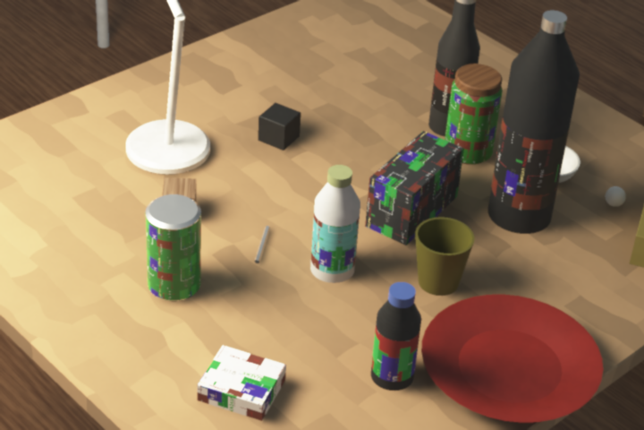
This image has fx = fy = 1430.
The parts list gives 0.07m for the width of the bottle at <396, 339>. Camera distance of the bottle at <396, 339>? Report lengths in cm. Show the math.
True size ≈ 7.0 cm, as given
Edges: (374, 333), (419, 338)
Size in the image = sqrt((419 - 374)^2 + (338 - 333)^2) = 45 px
Depth = focal length * true size / size in the image = 1430 * 7.0 / 45 = 222.4 cm
